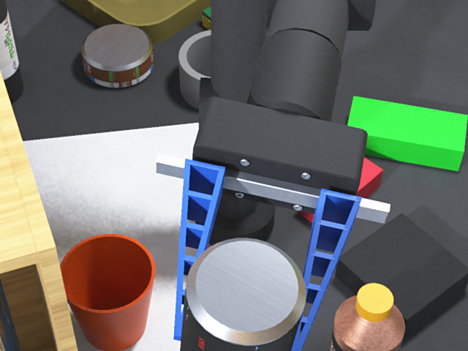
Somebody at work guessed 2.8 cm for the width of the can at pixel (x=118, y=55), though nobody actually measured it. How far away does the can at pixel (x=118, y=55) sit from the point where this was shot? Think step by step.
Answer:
True size ≈ 8.4 cm
Edges: (82, 56), (153, 56)
Apparent size = 153 - 82 = 71 px
Focal length ≈ 950 px
Distance from the camera = focal length × true size / apparent size = 950 × 8.4 / 71 = 112.4 cm
